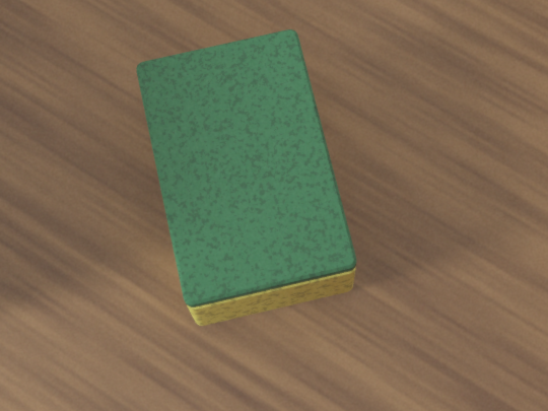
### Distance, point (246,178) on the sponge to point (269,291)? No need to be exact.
4 centimetres

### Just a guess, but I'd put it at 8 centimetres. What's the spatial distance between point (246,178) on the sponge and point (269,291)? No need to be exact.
4 centimetres

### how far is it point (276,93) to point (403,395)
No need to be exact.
12 centimetres

